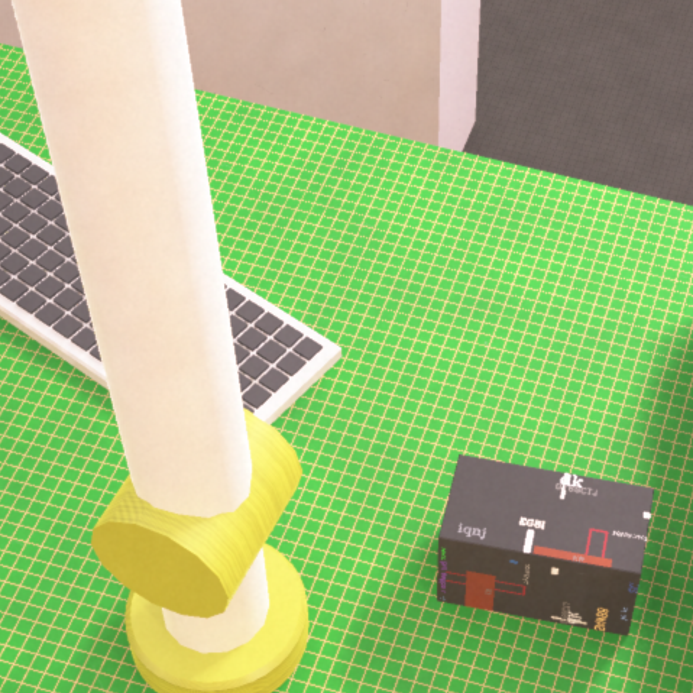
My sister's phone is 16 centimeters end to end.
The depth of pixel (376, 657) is 113 centimeters.
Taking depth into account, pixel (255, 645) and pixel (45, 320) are 33 centimeters apart.
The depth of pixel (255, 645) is 110 centimeters.
